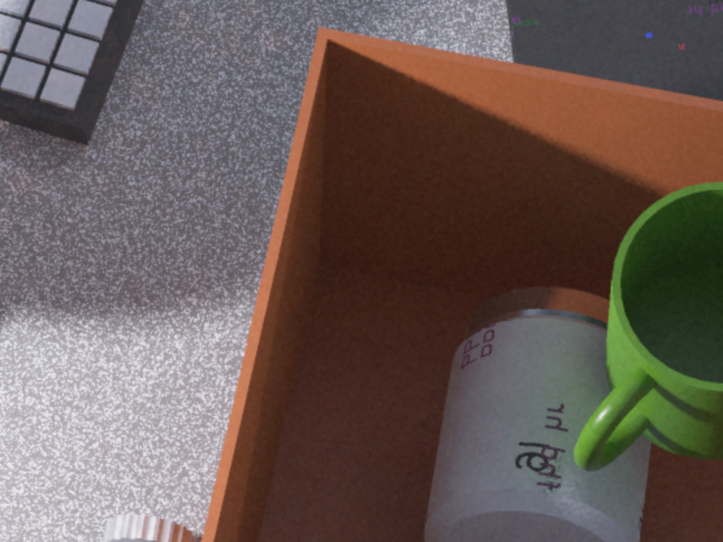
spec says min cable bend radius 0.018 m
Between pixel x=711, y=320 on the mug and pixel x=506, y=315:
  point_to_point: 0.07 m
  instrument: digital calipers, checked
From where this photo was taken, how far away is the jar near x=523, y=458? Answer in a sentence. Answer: It's 1.02 m away.
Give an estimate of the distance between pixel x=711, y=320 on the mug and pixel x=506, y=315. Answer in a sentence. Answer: You said it's 0.07 m.
